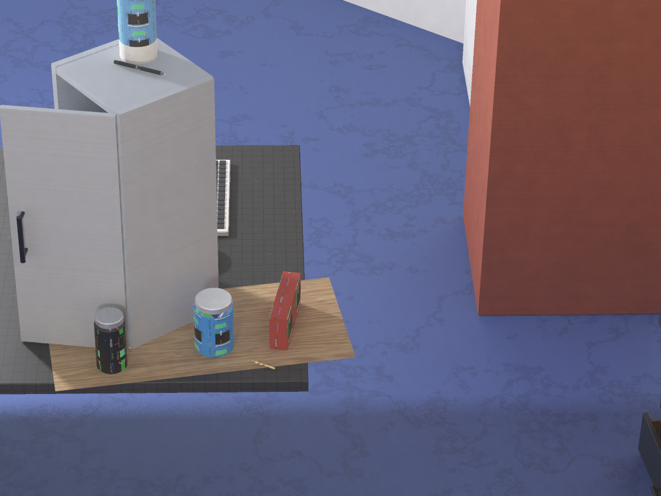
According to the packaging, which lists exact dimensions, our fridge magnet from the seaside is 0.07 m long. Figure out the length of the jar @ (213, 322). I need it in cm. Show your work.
Distance ≈ 421.1 cm
Endpoints: (213, 287), (215, 357)
Apparent span = √((215 − 213)² + (357 − 287)²) = 70 px
Focal length ≈ 2020 px
Actual span = distance × apparent span ÷ focal length = 421.1 × 70 ÷ 2020 = 14.6 cm
